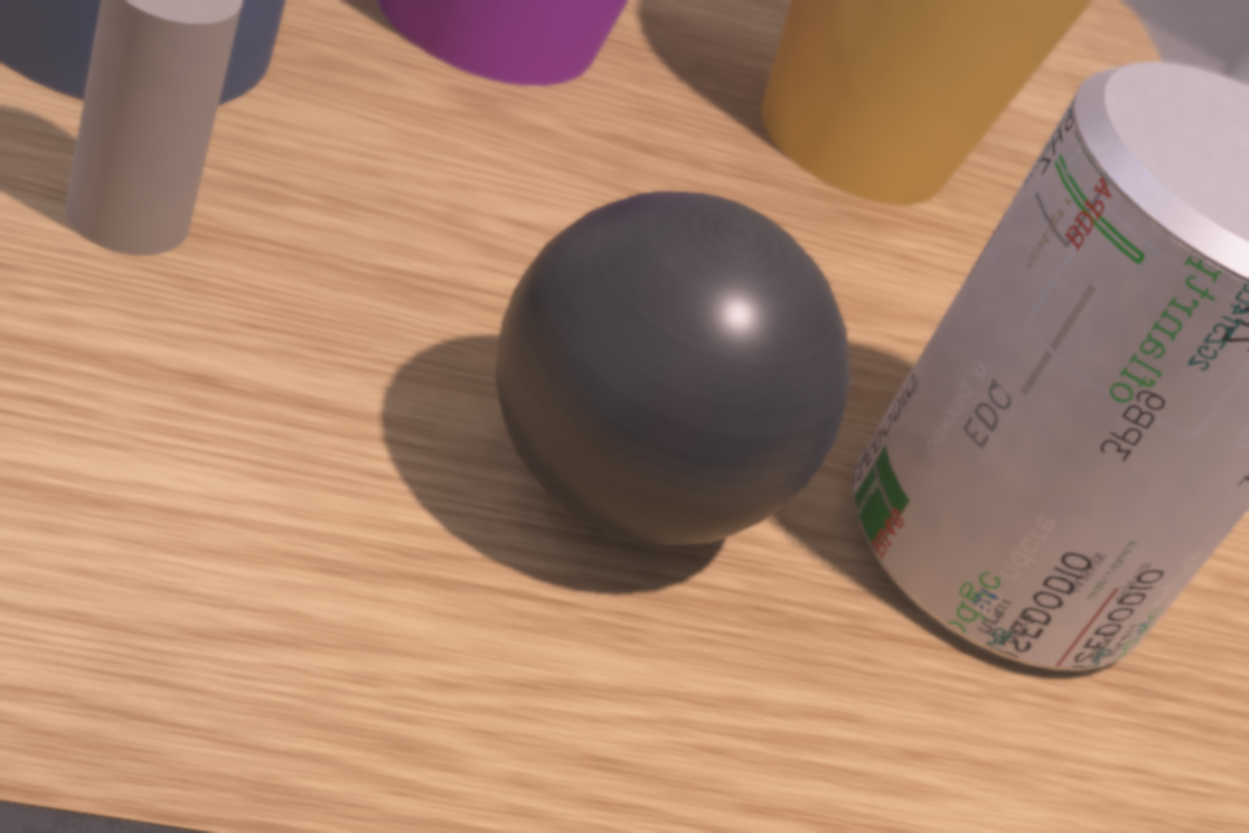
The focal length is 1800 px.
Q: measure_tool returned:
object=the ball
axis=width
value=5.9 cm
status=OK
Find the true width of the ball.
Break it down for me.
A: Physical size = 5.9 cm (given)
No estimate is needed, so the answer is 5.9 cm.
